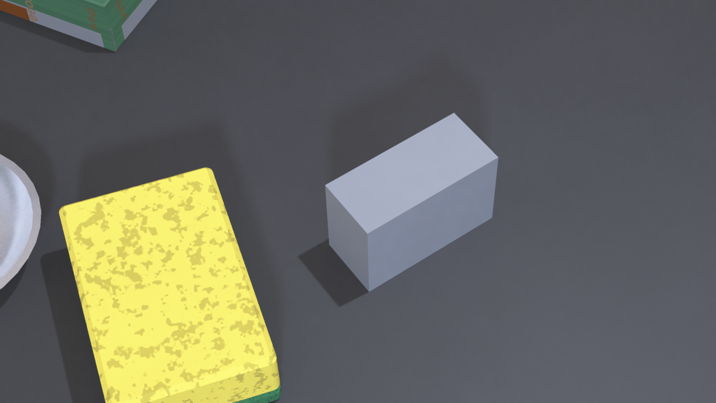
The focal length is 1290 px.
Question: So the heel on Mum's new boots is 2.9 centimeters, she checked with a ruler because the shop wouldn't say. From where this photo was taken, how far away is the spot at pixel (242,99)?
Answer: Somewhere near 51.8 centimeters.

